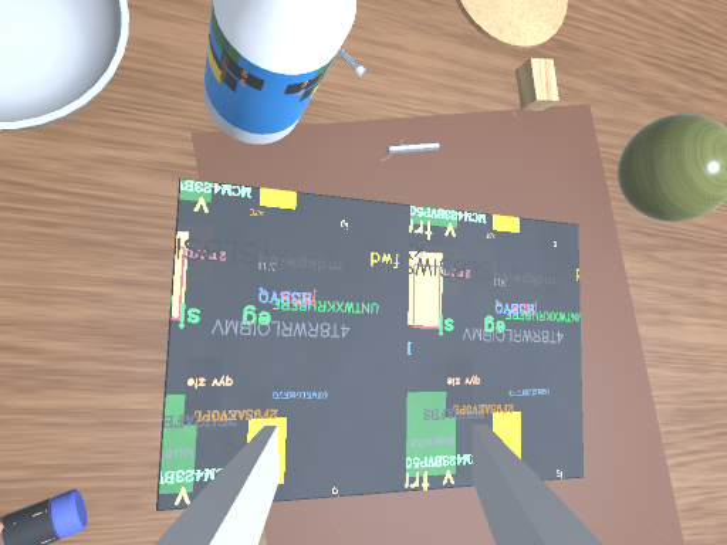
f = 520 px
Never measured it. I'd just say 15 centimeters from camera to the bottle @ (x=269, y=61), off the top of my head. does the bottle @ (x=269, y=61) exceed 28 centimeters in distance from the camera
No
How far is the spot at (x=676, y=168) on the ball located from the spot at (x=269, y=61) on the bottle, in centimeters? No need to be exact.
24 centimeters
